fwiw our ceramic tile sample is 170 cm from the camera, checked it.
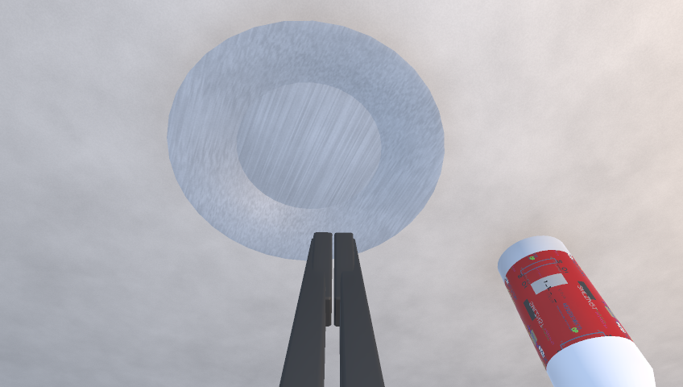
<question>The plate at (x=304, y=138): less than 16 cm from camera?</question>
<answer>Nope</answer>
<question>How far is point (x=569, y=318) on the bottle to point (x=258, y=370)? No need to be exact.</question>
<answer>~29 cm</answer>
